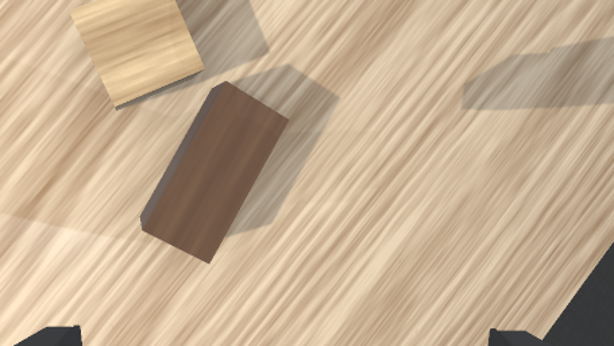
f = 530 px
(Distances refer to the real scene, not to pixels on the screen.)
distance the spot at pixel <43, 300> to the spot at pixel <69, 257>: 3 centimeters
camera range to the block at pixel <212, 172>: 27 centimeters
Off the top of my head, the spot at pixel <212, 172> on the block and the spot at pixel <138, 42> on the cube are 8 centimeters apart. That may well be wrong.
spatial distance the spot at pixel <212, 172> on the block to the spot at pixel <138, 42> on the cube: 7 centimeters
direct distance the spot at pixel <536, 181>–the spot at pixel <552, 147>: 3 centimeters
